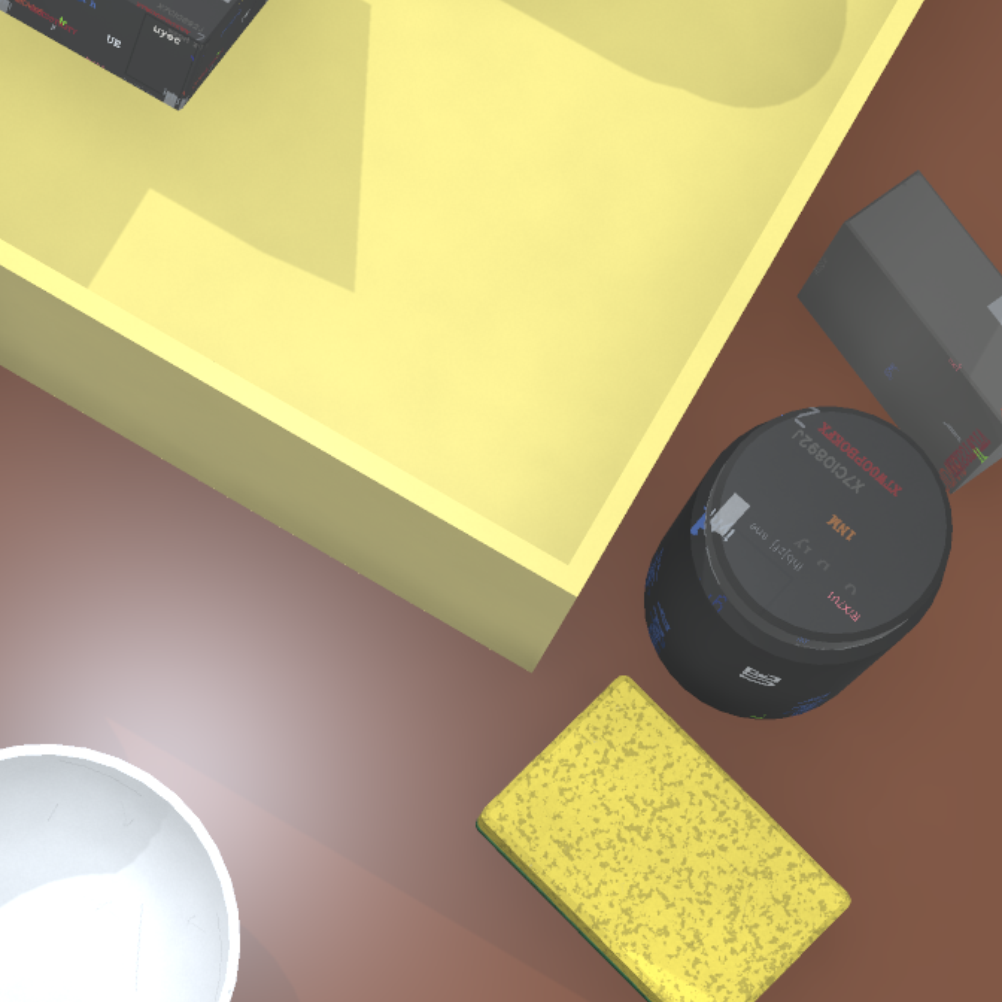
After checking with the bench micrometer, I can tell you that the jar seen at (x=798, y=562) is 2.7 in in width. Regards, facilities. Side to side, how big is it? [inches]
2.7 in

